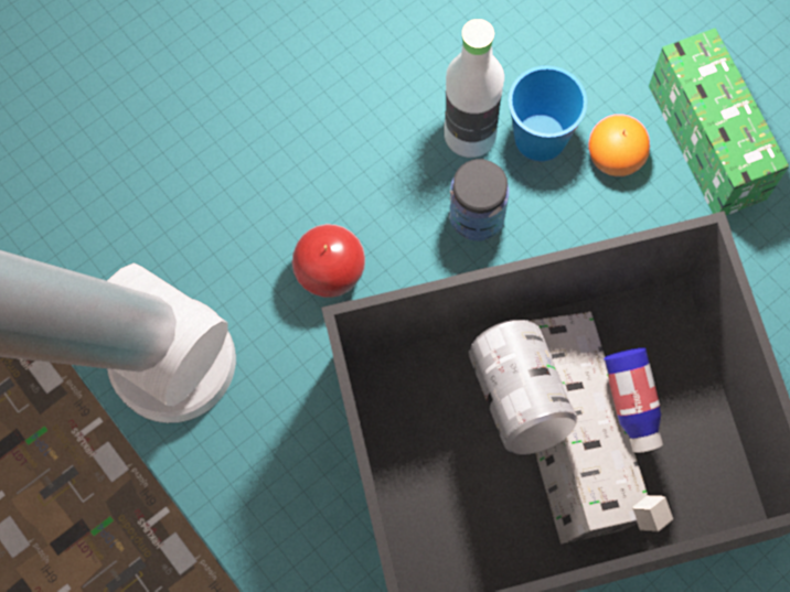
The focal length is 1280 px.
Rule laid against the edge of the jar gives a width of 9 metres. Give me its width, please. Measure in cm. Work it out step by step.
9 metres can't be right, so I'll go by the picture.
Depth ≈ 132.8 cm
Edges: (450, 196), (507, 204)
Span in pixels = √((507 − 450)² + (204 − 196)²) = 58 px
Actual span = depth × span in pixels ÷ focal length = 132.8 × 58 ÷ 1280 = 6.0 cm
